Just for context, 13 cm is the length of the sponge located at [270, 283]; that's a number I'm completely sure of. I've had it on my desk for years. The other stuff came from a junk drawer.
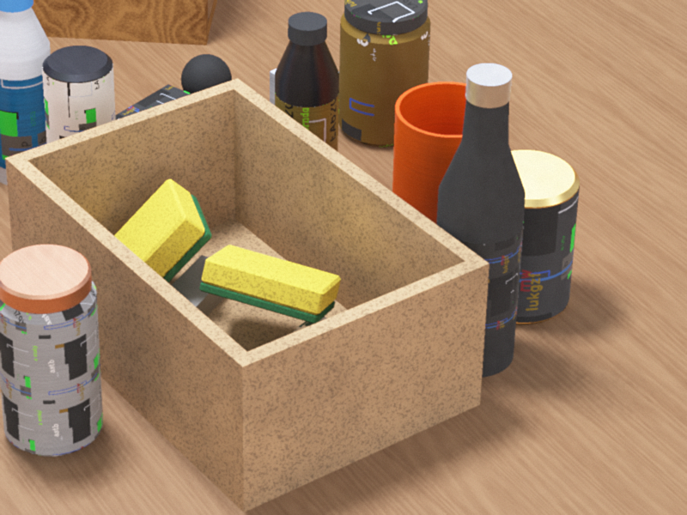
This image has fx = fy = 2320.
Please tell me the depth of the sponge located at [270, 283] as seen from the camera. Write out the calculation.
Real size ~ 13.0 cm (as stated)
Edges: (204, 265), (335, 302)
Apparent size = sqrt((335 - 204)**2 + (302 - 265)**2) = 136 px
Distance from the camera = focal length * real size / apparent size = 2320 * 13.0 / 136 = 221.8 cm
